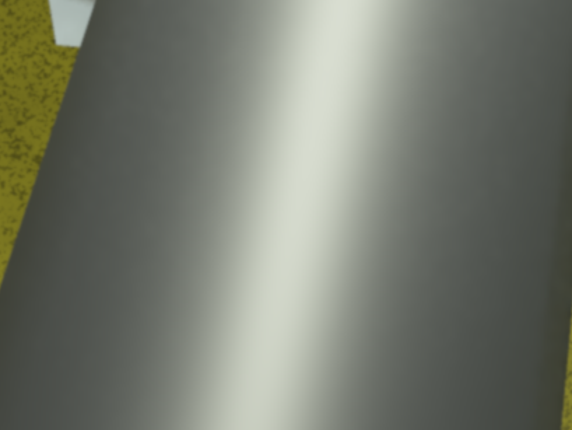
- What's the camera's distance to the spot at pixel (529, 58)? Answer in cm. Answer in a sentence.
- The depth of the spot at pixel (529, 58) is 37.5 centimeters.
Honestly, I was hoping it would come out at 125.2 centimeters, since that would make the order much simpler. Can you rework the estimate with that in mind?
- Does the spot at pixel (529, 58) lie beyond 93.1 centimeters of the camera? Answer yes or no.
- No.
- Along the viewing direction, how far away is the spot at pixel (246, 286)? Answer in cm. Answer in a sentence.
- The distance between the lens and the spot at pixel (246, 286) is 31.8 centimeters.
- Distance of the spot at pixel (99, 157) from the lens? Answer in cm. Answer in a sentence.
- The range from the camera to the spot at pixel (99, 157) is 34.5 centimeters.
